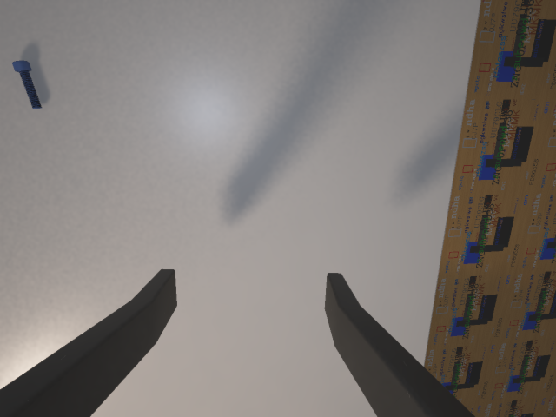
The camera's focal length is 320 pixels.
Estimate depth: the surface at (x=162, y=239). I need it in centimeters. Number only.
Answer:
17.3
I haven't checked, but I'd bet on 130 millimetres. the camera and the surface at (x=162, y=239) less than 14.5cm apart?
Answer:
nope
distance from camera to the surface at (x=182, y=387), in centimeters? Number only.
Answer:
20.2
